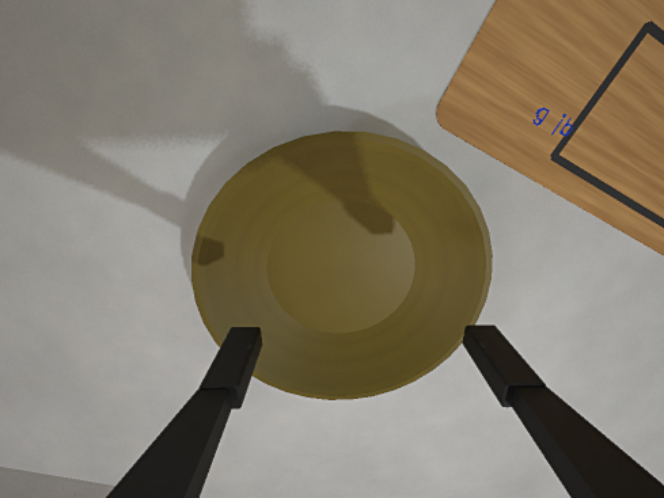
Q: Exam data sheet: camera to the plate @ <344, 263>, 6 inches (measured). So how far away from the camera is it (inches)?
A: That's 6 inches.
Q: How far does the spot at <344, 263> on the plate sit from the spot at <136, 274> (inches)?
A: Straight line: 4 inches.
